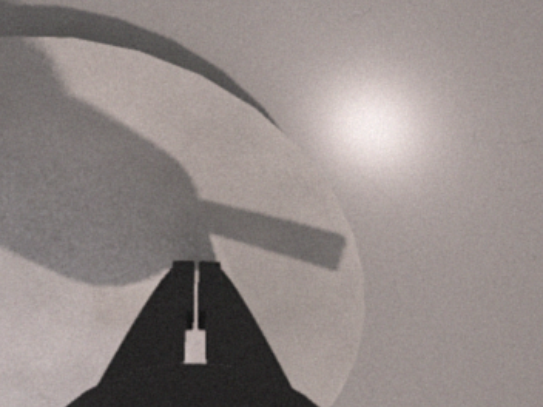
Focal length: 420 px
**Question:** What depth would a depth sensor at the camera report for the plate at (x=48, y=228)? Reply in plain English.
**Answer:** The z-distance from the camera to the plate at (x=48, y=228) is 14.1 centimetres.

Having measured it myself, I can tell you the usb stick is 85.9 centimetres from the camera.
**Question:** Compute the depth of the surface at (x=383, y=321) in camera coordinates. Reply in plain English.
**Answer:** The distance from the camera to the surface at (x=383, y=321) is 18.6 centimetres.

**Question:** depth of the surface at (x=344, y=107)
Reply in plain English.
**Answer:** Seen from the camera, the surface at (x=344, y=107) lies at a depth of 14 centimetres.

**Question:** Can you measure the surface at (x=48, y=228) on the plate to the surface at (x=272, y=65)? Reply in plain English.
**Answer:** The segment joining the surface at (x=48, y=228) on the plate and the surface at (x=272, y=65) has a length of 9.6 centimetres.

